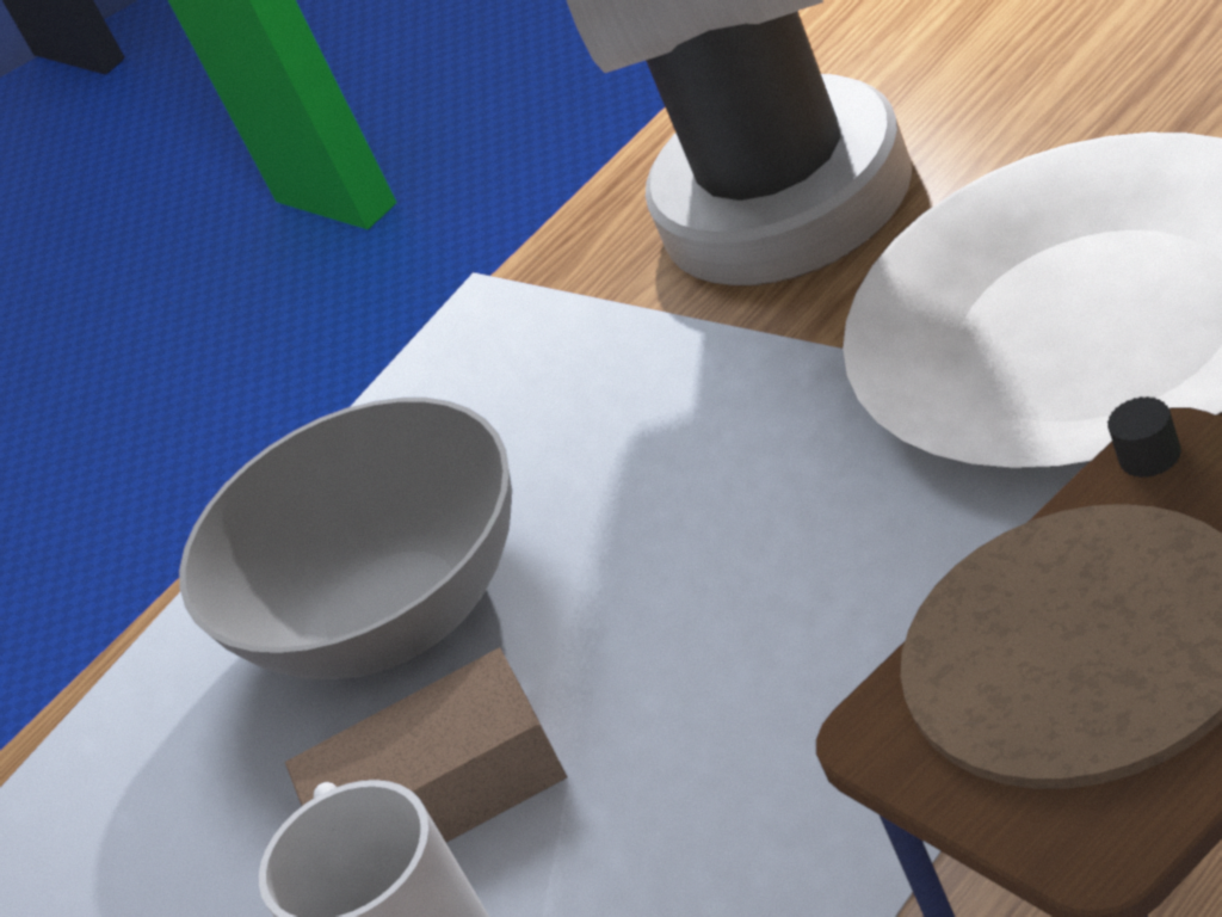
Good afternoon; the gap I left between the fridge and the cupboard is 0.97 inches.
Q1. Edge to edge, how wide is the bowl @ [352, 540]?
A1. 6.1 inches

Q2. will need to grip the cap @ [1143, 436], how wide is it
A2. 0.7 inches

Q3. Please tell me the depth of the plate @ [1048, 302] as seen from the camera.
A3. 50.8 inches

